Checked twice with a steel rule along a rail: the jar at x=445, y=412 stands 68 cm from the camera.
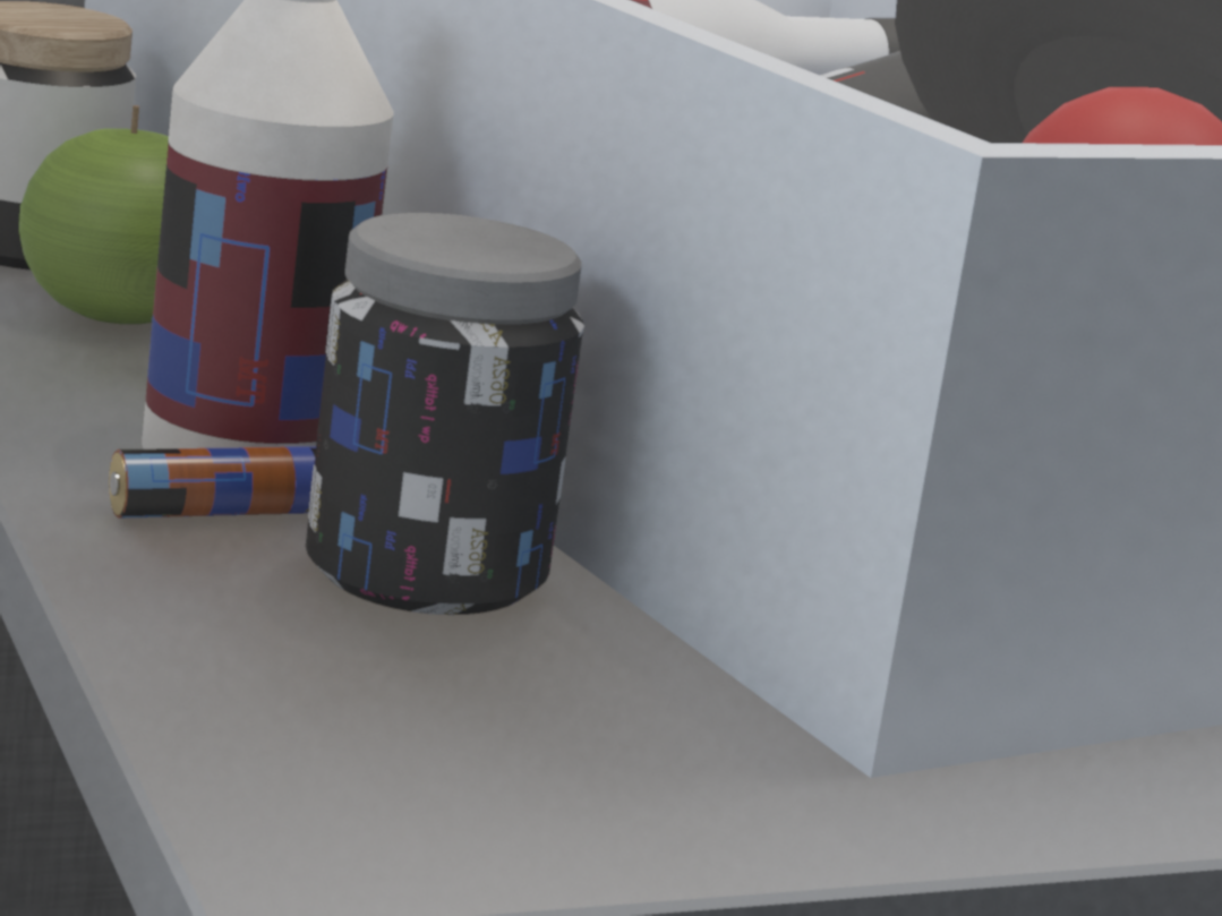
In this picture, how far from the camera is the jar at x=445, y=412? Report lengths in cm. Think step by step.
Distance from the camera = 68.0 cm (given)
No estimate is needed, so the answer is 68.0 cm.
